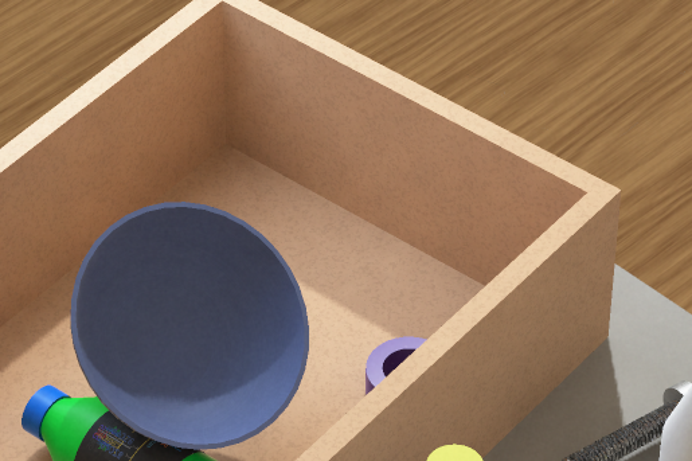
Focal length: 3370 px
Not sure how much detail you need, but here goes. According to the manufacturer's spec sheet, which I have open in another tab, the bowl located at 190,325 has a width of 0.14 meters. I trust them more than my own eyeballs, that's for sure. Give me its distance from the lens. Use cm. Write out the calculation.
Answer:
Physical size ~ 14.0 cm (from the question)
Endpoints: (100, 237), (278, 415)
Apparent size = sqrt((278 - 100)**2 + (415 - 237)**2) = 252 px
Depth = focal length * physical size / apparent size = 3370 * 14.0 / 252 = 187.2 cm
